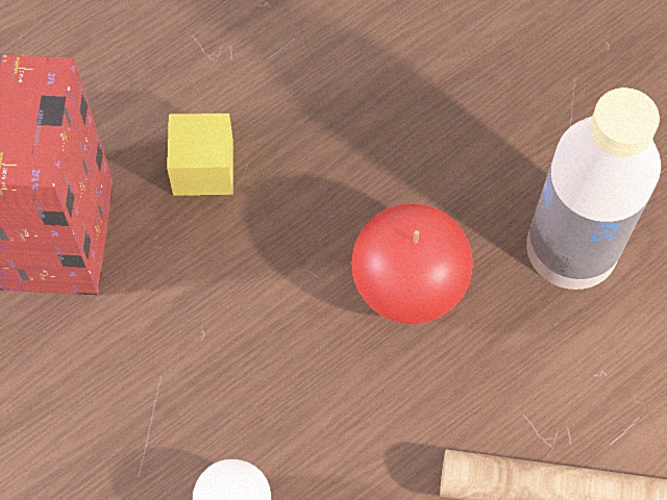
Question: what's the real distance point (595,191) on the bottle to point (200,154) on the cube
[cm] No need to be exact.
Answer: 22 cm

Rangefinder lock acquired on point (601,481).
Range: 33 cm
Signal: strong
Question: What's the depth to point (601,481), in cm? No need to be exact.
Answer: 33 cm

